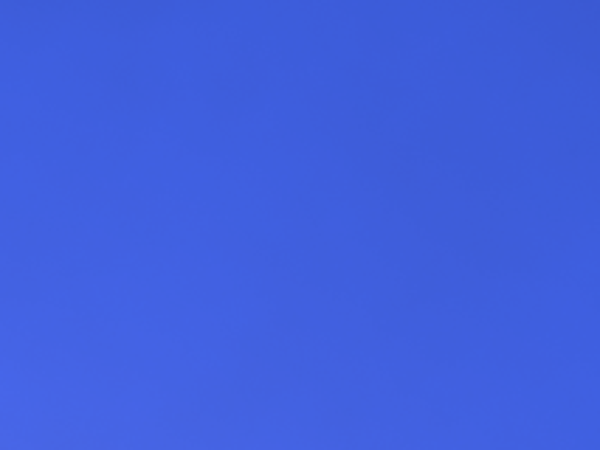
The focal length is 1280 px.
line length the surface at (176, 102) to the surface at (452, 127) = 5.8 cm
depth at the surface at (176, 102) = 26.8 cm
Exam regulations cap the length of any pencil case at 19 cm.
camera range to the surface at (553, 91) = 28 cm
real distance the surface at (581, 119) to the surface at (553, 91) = 0.8 cm
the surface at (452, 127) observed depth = 27.4 cm
